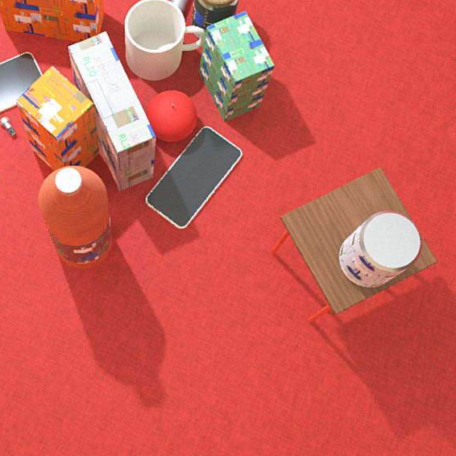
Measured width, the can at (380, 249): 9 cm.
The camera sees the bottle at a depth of 134 cm.
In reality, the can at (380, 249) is 9 cm wide.
